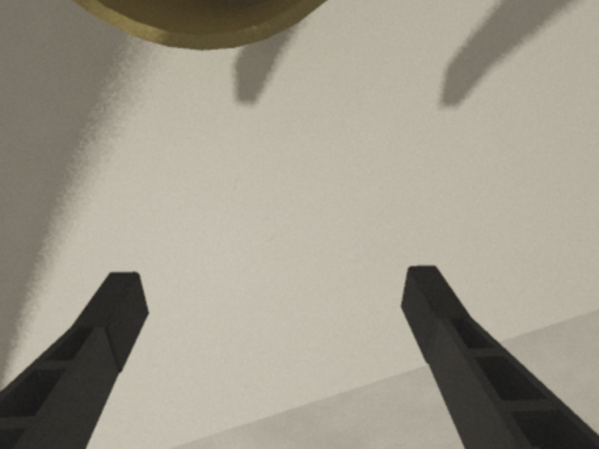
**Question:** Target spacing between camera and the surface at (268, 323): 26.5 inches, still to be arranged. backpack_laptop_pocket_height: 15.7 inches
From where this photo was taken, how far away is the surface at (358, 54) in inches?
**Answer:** 6

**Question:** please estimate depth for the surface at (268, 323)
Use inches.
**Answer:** 8.7

